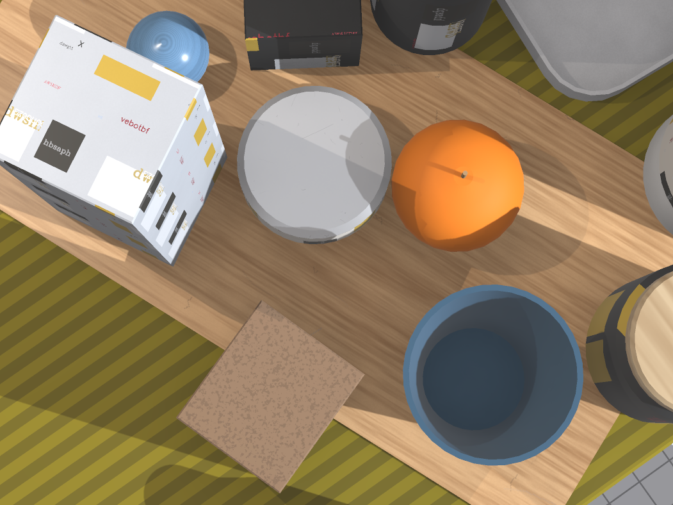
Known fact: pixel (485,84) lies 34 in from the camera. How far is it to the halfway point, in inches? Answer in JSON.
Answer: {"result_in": 17}
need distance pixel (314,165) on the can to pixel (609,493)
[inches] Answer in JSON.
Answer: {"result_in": 30.6}
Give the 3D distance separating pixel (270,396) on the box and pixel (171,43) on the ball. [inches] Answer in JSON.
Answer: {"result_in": 8.1}
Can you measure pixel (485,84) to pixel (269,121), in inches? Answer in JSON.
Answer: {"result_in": 5.2}
